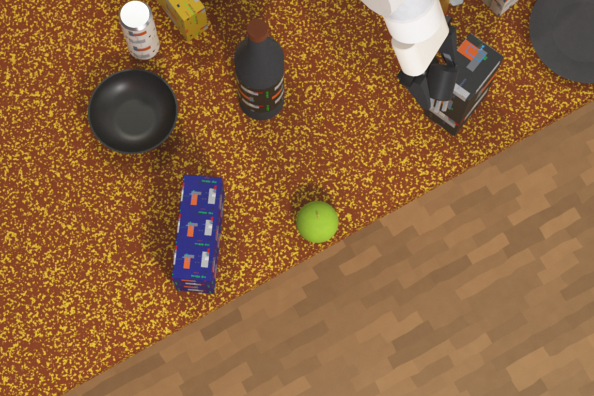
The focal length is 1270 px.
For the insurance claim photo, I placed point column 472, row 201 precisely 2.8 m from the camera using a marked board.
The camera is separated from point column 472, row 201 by 2.8 m.
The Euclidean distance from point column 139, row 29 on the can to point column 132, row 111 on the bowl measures 0.16 m.
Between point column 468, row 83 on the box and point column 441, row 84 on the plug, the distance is 0.22 m.
